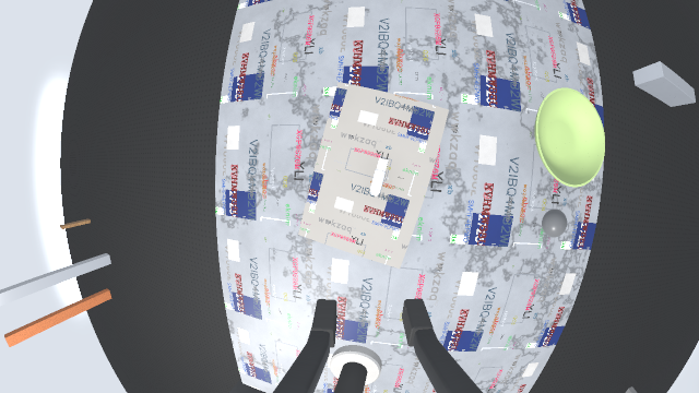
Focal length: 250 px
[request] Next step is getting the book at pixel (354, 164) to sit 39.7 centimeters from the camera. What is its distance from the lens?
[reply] 32.6 centimeters
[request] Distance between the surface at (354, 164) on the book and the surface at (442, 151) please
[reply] 11.8 centimeters
